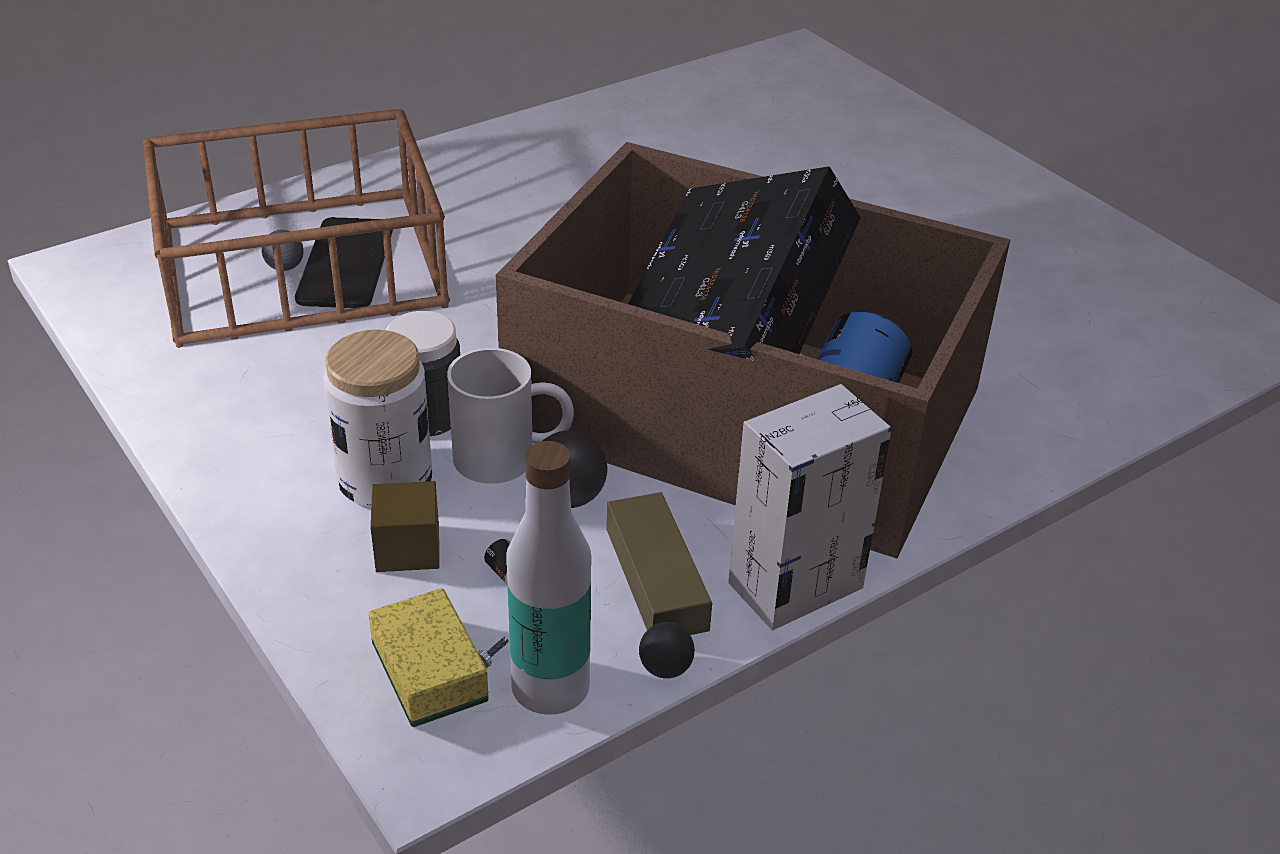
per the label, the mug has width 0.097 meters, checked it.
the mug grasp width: 0.097 meters.
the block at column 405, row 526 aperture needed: 0.048 meters.
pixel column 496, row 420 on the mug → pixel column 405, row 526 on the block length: 0.117 meters.
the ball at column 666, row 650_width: 0.037 meters.
